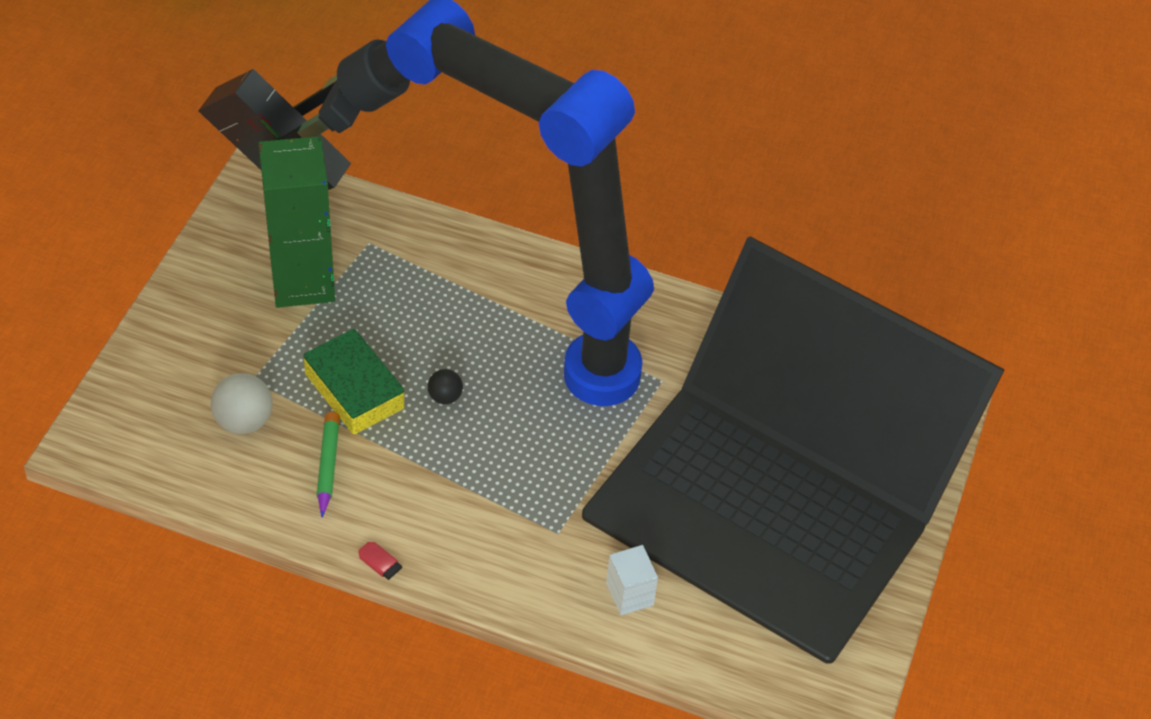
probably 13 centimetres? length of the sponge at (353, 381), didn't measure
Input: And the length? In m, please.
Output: 0.11 meters
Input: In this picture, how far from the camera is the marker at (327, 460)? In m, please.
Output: 2.2 meters
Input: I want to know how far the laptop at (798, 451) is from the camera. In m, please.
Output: 2.24 meters
